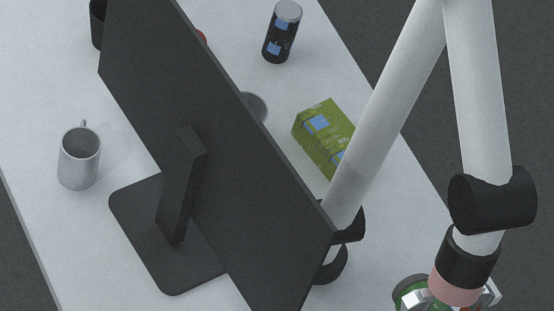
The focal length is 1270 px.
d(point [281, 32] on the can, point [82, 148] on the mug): 0.43 metres
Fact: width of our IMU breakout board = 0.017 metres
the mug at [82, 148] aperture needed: 0.07 metres
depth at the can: 2.33 metres
